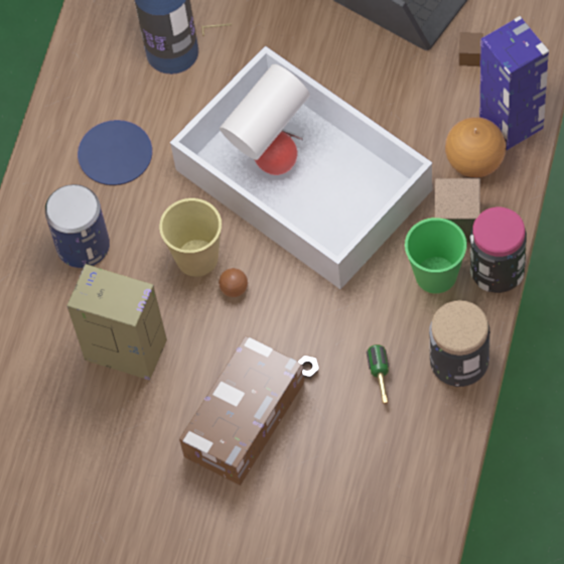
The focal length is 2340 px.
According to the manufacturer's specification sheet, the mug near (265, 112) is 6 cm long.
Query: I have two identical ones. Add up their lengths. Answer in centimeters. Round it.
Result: 12
